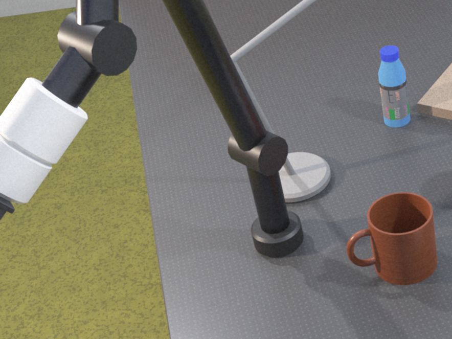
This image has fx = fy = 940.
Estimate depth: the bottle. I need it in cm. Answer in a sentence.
Along the camera's viewing axis, the bottle is 155 centimeters out.
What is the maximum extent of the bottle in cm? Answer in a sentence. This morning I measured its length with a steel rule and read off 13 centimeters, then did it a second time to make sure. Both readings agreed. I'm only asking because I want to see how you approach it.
Along its longest axis, the bottle measures 13 centimeters.
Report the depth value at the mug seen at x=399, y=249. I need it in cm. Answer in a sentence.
Seen from the camera, the mug seen at x=399, y=249 lies at a depth of 115 centimeters.
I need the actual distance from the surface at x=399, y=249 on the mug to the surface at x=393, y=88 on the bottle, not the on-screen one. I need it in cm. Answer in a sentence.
The 3D distance between the surface at x=399, y=249 on the mug and the surface at x=393, y=88 on the bottle comes to 34 centimeters.
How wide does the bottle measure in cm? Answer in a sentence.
The bottle measures 4 centimeters across.
